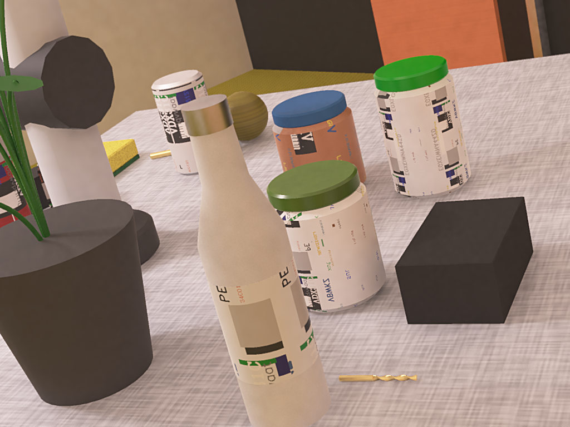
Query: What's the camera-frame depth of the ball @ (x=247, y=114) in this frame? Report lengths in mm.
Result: 1310 millimeters.
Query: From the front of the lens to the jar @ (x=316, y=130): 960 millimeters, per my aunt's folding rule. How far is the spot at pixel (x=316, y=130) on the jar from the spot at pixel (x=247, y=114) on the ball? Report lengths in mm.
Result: 278 millimeters.
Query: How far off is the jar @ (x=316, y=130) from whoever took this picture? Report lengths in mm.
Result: 960 millimeters.
